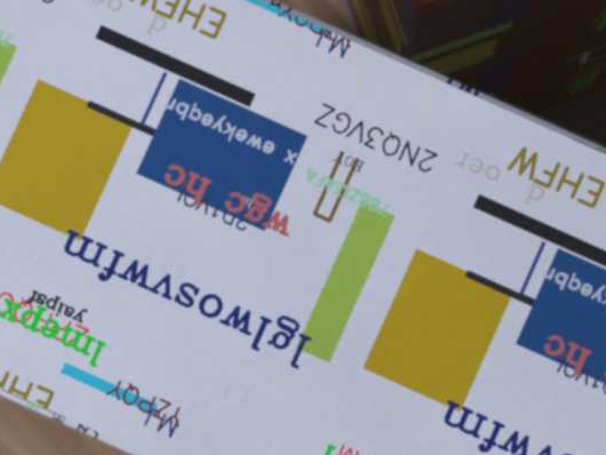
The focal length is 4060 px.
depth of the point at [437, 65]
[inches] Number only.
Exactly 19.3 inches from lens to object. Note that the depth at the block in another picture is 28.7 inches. 19.3
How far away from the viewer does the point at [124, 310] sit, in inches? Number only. 16.2
